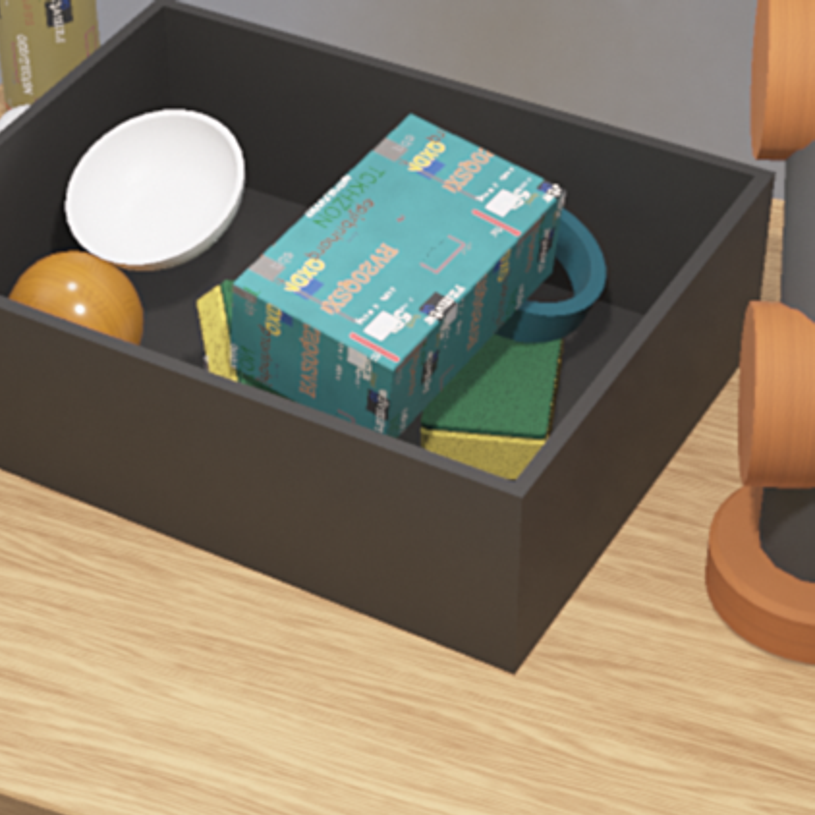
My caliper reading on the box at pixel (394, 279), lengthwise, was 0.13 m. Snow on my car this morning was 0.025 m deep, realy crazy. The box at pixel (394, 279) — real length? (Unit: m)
0.13 m
